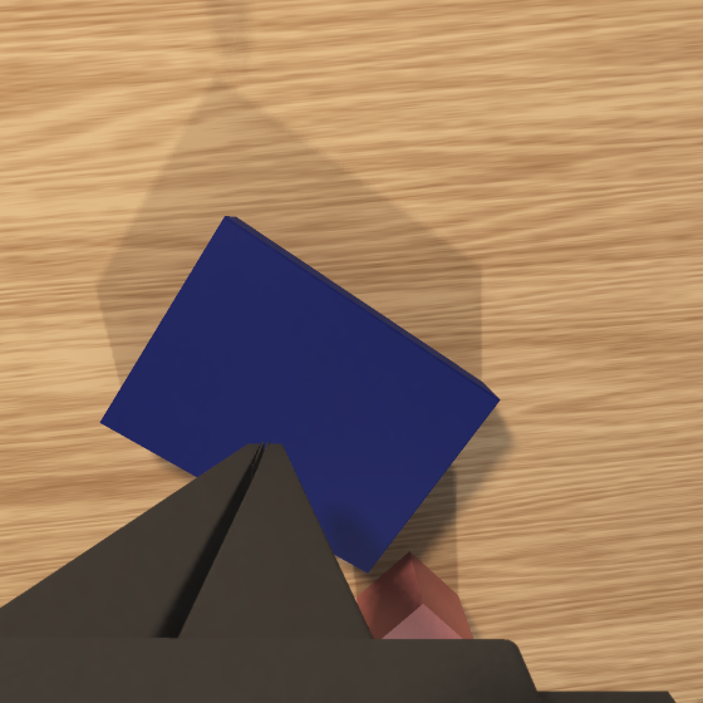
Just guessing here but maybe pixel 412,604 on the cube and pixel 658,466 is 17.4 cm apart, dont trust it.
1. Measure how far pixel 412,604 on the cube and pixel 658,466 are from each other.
~13.1 cm
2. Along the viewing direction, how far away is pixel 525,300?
~22 cm
